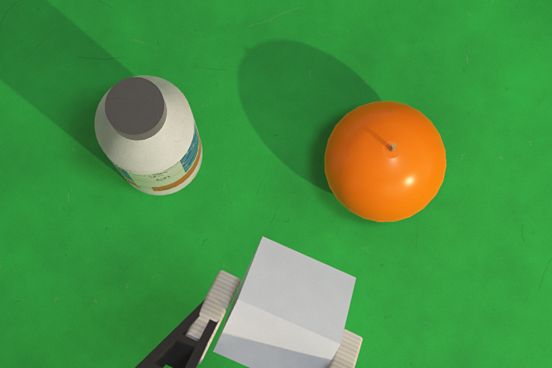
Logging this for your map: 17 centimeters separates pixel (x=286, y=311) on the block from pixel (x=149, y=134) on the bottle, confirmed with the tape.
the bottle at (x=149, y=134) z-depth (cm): 49
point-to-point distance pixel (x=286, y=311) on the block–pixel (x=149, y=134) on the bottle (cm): 17
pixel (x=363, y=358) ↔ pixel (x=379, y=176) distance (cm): 12
